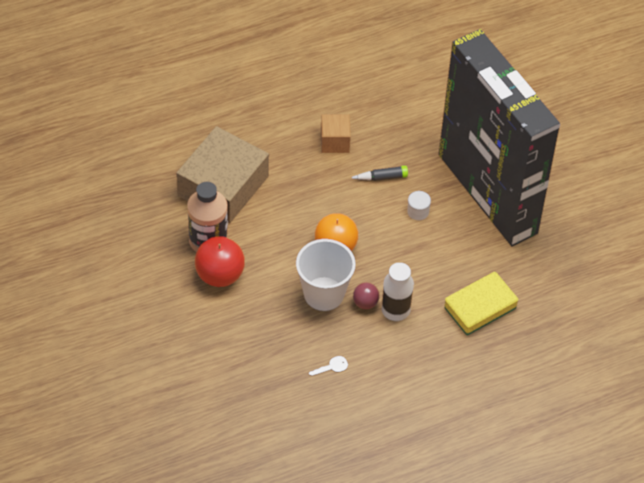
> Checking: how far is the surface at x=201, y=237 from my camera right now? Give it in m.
~3 m
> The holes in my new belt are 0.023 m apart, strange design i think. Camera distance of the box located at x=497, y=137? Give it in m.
~3 m
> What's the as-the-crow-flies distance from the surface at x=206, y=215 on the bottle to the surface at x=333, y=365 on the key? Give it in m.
~0.3 m
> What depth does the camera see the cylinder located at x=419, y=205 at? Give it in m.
~3.1 m
